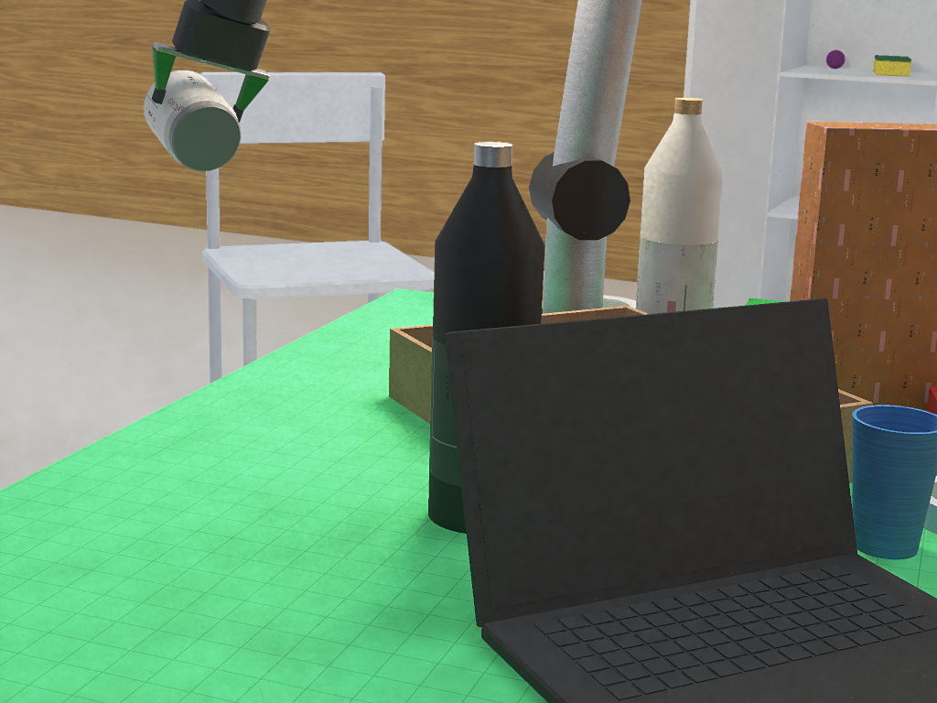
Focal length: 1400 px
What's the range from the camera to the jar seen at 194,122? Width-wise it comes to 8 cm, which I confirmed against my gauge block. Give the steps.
Actual size = 8.0 cm (from the question)
Edge pixels: (163, 143), (223, 98)
Apparent size = √((223 − 163)² + (143 − 98)²) = 75 px
Distance from the camera = focal length × actual size / apparent size = 1400 × 8.0 / 75 = 149.3 cm
